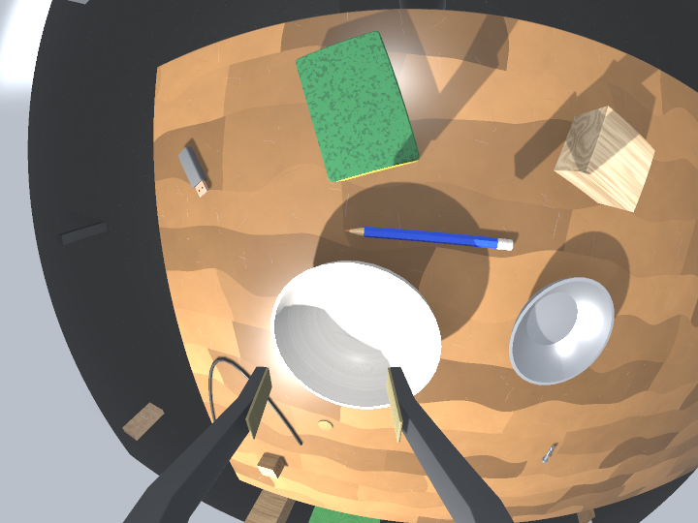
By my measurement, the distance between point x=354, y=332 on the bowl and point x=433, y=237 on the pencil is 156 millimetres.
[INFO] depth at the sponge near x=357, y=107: 240 millimetres.
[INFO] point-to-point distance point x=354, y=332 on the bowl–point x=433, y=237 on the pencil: 156 millimetres.
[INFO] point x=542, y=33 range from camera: 197 millimetres.
